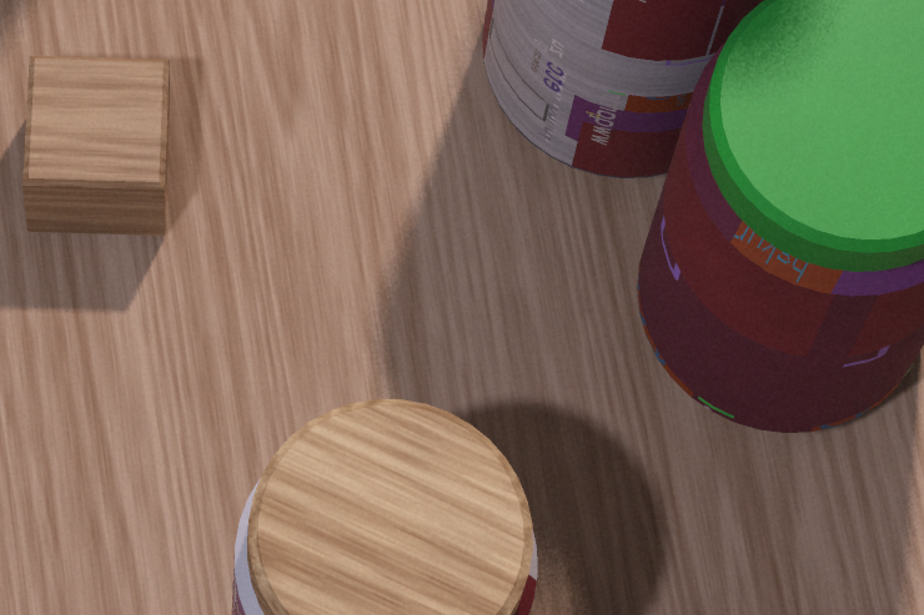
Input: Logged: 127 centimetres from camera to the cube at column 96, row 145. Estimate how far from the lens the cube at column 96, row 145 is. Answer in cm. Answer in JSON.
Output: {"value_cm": 127}
